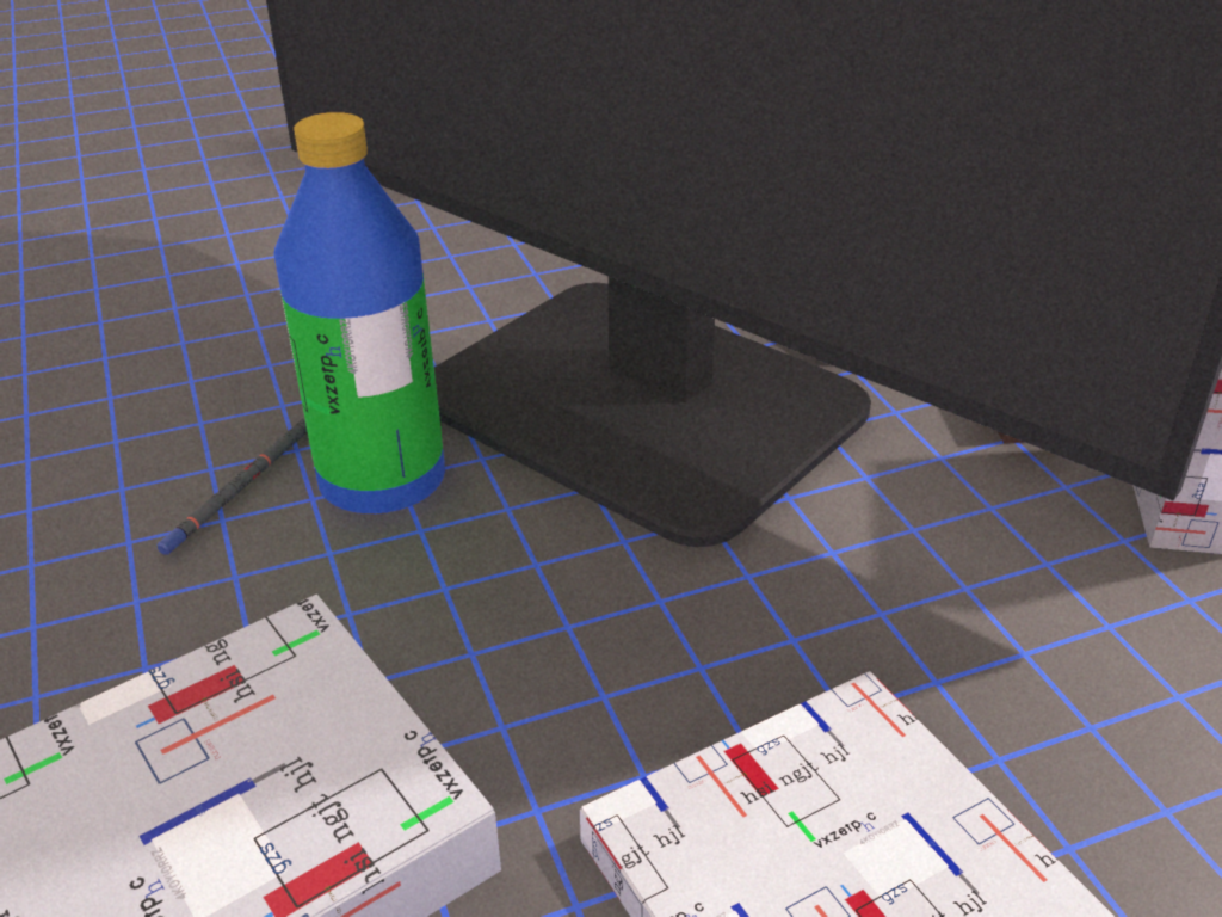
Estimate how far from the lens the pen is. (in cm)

65.1

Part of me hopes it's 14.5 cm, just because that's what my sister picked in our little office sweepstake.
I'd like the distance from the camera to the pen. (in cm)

65.1

